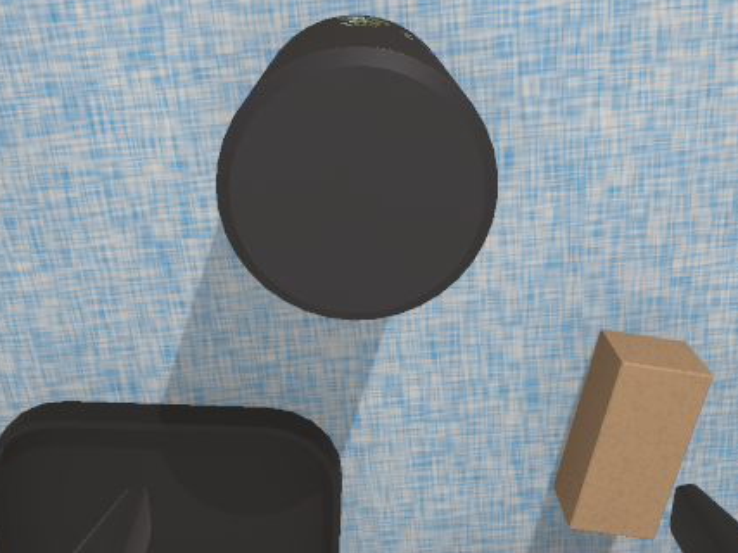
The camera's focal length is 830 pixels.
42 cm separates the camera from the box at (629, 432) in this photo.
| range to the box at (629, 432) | 42 cm |
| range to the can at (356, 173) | 26.6 cm |
